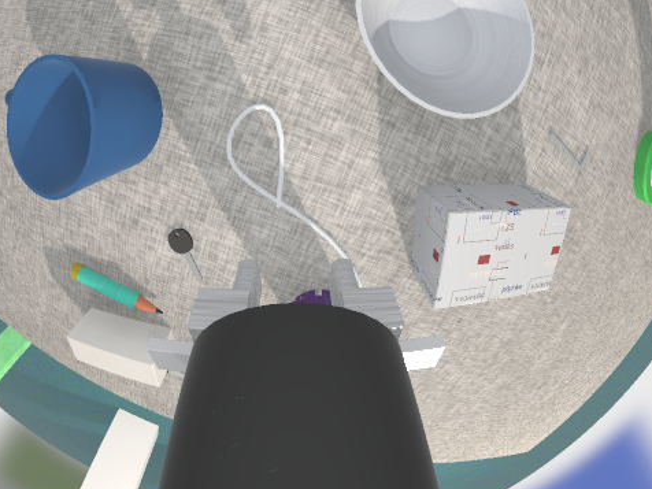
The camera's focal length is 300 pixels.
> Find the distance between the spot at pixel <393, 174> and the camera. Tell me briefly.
Its depth is about 21 cm.
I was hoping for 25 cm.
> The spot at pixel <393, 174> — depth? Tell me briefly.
I'd say 21 cm.
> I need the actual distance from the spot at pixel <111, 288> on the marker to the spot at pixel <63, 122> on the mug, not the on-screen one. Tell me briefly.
About 15 cm, straight-line.
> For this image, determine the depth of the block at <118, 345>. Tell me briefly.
Around 23 cm.
